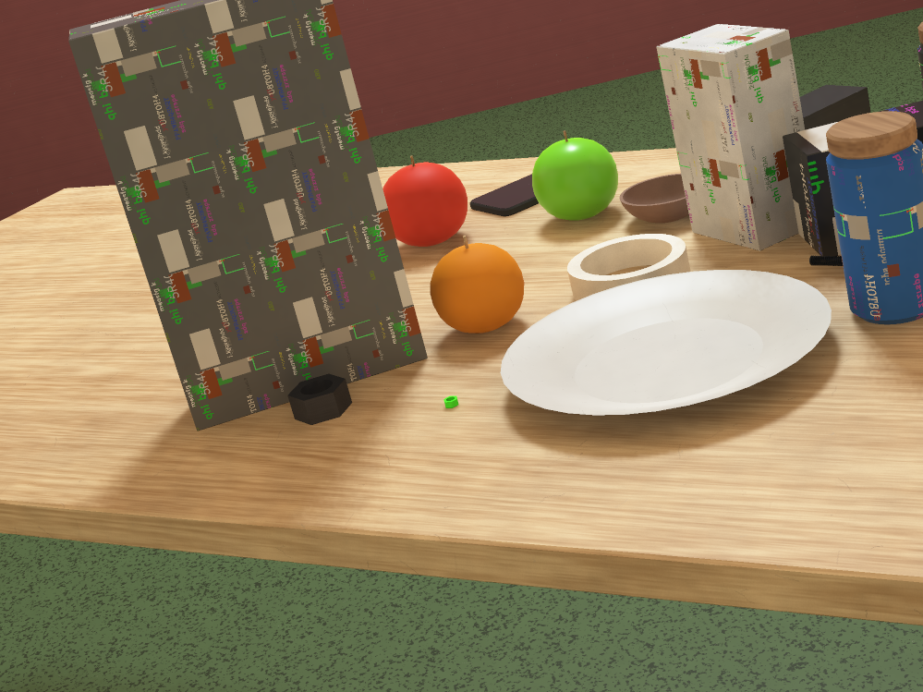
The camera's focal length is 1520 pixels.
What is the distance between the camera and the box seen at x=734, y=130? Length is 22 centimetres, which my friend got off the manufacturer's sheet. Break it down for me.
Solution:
Real span = 22.0 cm (from the question)
Endpoints: (719, 24), (763, 248)
Span in the image = sqrt((763 - 719)**2 + (248 - 24)**2) = 228 px
Depth = focal length * real span / span in the image = 1520 * 22.0 / 228 = 146.7 cm
